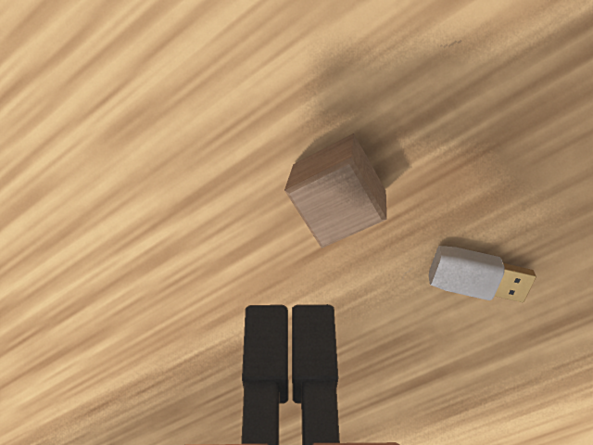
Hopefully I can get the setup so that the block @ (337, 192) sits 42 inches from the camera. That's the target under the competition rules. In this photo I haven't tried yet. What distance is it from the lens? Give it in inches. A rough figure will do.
7 inches, roughly.
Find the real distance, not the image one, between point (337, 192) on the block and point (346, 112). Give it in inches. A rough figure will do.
That's roughly 1 inch.
